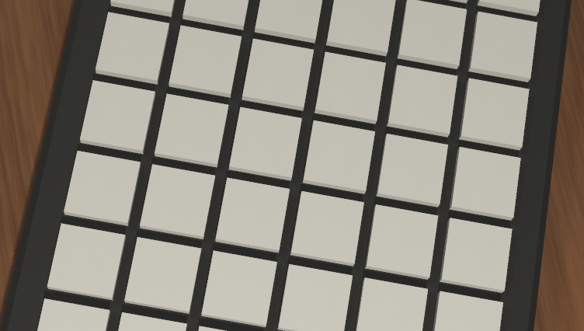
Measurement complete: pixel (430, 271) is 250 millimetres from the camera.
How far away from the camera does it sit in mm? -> 250 millimetres
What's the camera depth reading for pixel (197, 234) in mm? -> 247 millimetres
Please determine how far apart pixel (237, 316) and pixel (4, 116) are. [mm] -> 62 millimetres
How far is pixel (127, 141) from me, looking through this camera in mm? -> 250 millimetres
